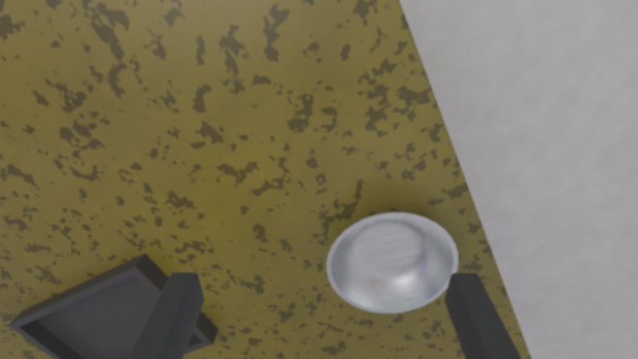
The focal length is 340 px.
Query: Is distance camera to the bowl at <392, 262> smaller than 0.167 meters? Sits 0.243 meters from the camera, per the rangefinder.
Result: No.
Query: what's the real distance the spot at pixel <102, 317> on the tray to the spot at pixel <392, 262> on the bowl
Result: ~0.237 meters.
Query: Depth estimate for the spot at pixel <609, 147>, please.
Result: ~0.857 meters.
